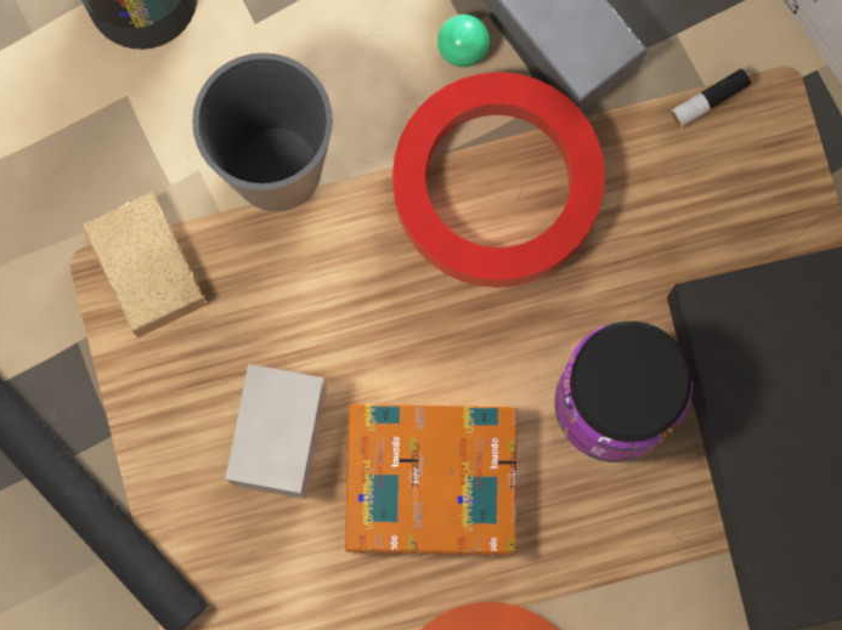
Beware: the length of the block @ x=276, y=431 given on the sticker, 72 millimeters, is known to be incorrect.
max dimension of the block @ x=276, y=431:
61 millimeters
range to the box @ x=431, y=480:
1089 millimeters
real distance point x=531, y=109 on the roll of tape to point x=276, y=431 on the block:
215 millimeters
